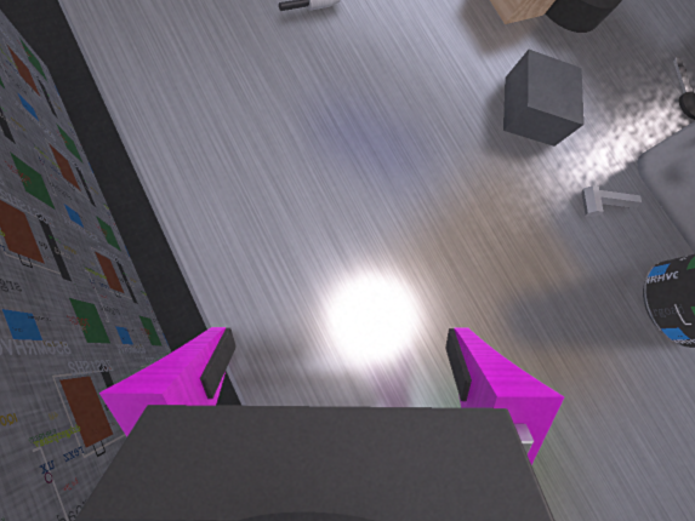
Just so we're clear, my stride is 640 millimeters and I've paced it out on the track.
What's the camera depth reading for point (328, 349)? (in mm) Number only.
153
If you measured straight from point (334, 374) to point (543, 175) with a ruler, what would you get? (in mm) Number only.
176
